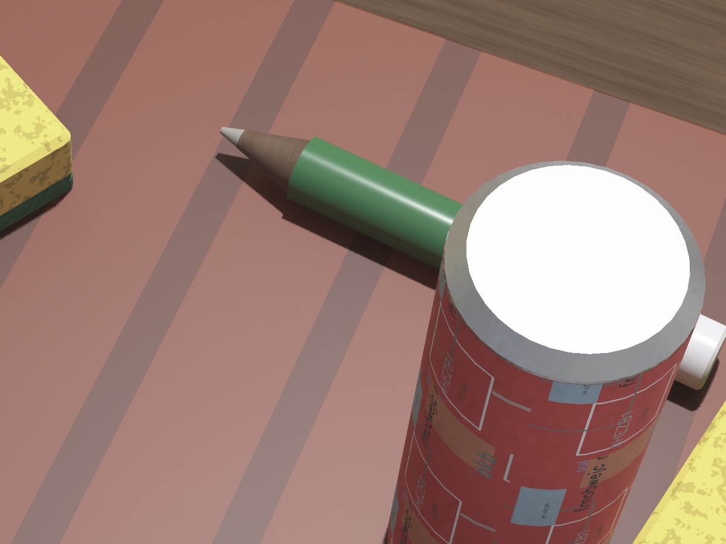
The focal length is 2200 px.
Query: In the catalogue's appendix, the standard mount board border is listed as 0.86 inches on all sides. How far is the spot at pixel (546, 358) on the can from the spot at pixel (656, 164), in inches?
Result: 8.1
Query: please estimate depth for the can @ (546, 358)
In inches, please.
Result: 16.8
